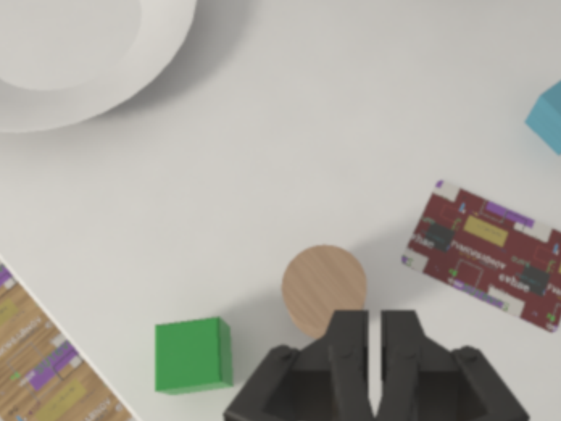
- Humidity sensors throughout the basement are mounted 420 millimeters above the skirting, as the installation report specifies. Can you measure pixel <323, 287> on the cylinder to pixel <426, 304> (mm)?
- 61 millimeters
